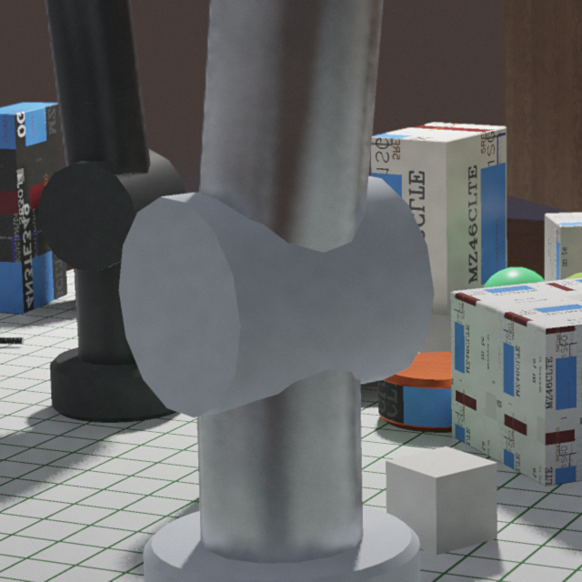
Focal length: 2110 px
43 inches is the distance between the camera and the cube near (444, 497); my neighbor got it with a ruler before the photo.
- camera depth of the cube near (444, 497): 43 inches.
